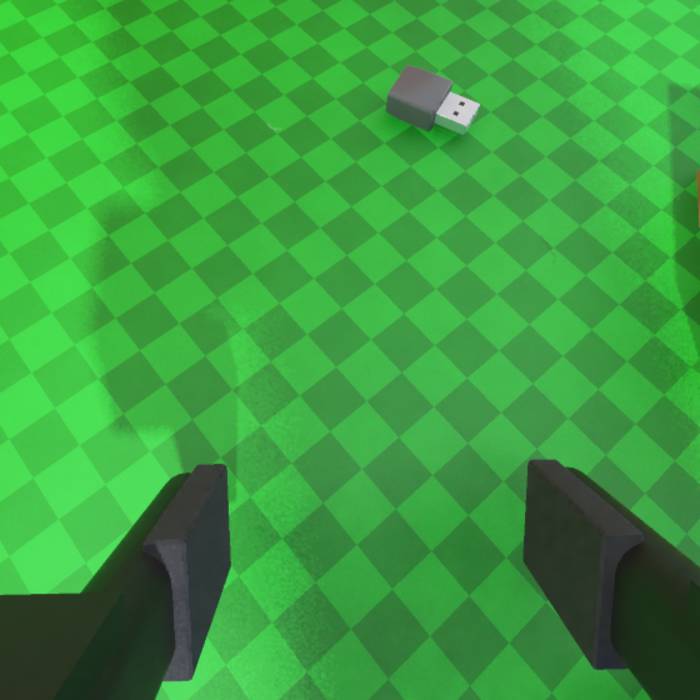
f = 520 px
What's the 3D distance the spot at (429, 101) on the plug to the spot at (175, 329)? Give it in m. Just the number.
0.115
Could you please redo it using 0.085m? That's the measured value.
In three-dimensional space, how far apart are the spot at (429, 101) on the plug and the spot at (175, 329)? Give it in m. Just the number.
0.085
